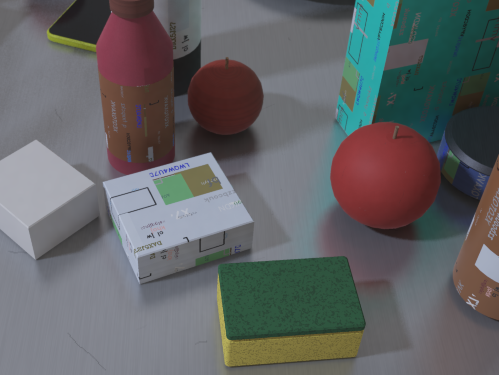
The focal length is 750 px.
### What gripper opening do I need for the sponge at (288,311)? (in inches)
3.4

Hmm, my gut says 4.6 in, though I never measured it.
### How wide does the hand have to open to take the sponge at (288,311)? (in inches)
3.4

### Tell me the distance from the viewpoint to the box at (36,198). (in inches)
20.4

